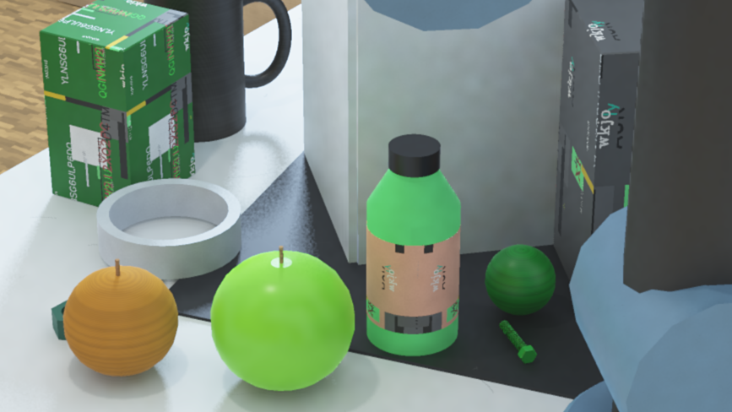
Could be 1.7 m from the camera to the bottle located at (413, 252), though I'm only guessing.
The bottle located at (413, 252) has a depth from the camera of 1.16 m.
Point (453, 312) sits 1.19 m from the camera.
